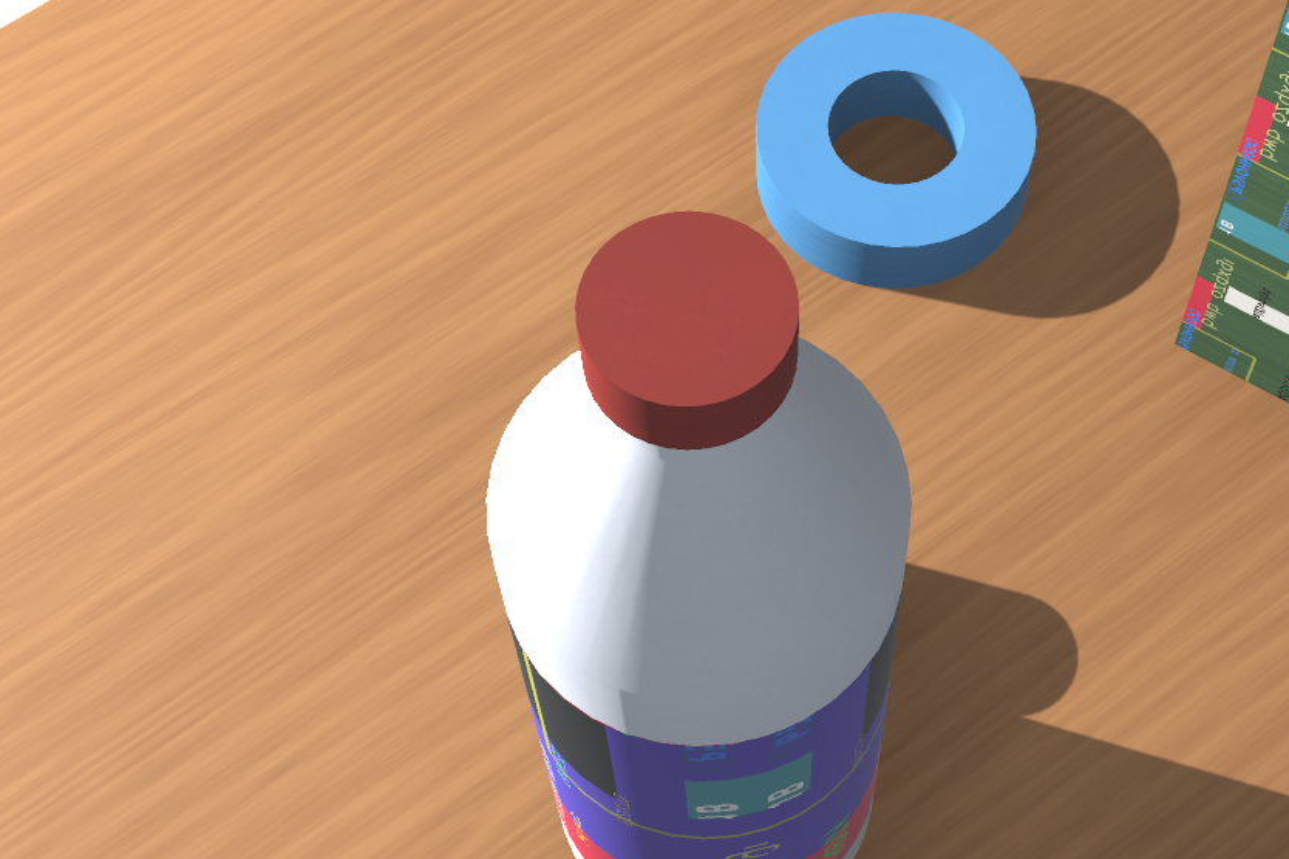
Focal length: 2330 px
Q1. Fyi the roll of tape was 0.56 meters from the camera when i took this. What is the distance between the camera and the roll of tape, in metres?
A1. 0.56

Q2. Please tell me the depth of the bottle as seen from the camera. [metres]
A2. 0.339

